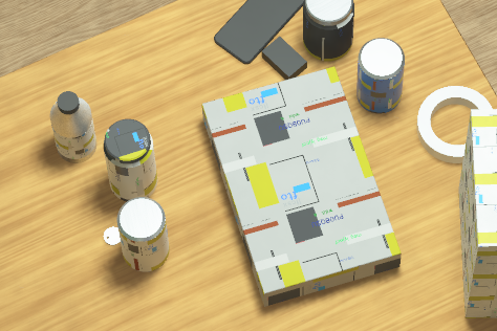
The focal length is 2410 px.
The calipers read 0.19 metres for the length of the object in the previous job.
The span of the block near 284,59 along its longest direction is 0.06 metres.
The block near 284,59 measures 0.04 metres across.
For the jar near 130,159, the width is 0.07 metres.
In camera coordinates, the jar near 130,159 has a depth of 3.29 metres.
